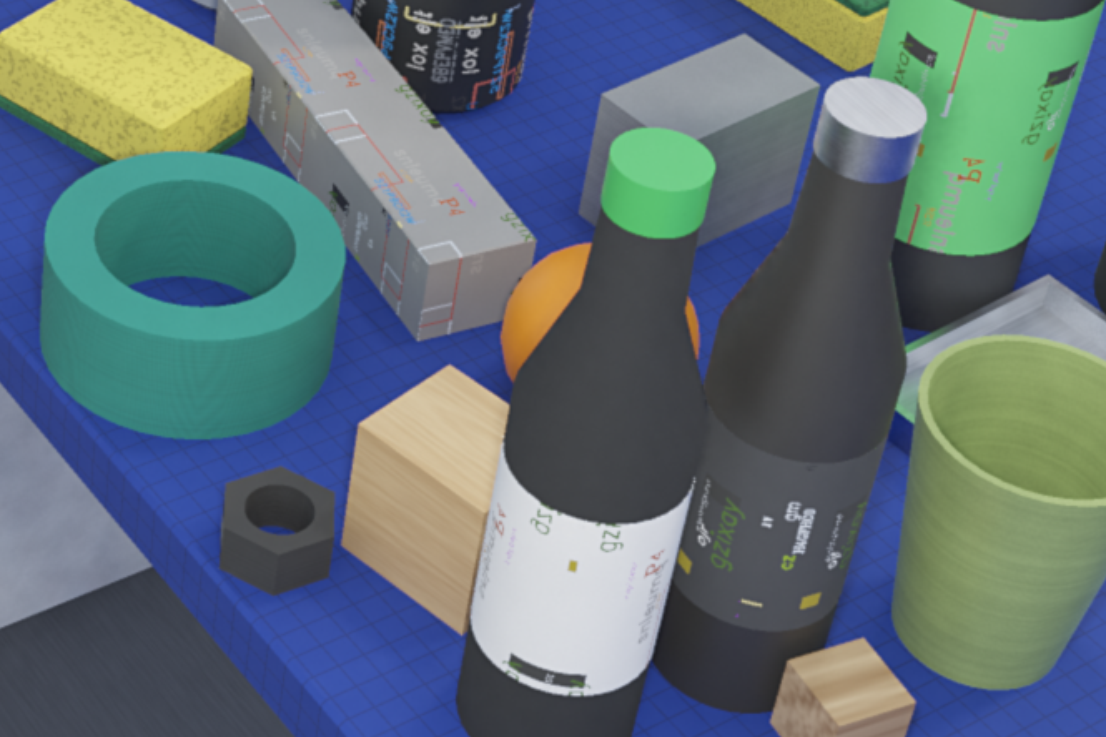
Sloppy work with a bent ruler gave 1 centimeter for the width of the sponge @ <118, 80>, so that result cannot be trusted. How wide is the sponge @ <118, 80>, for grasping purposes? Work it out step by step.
Distance ~ 116.9 cm
Edges: (83, 155), (157, 17)
Size in the image = sqrt((157 - 83)**2 + (155 - 17)**2) = 157 px
Focal length ~ 2800 px
Physical size = distance * size in the image / focal length = 116.9 * 157 / 2800 = 6.6 cm
